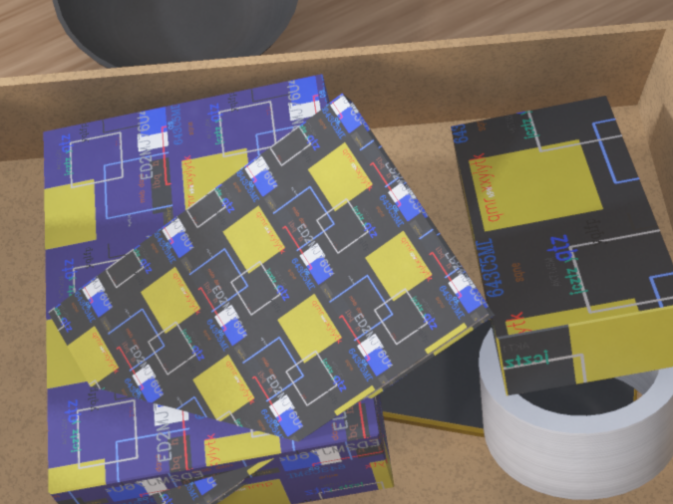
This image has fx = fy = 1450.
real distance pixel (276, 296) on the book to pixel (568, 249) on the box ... 0.15 m.
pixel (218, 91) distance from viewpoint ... 0.811 m.
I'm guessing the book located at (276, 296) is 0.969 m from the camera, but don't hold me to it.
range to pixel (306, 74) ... 0.809 m.
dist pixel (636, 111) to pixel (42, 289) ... 0.366 m.
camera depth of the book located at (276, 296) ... 0.668 m.
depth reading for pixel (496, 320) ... 0.681 m.
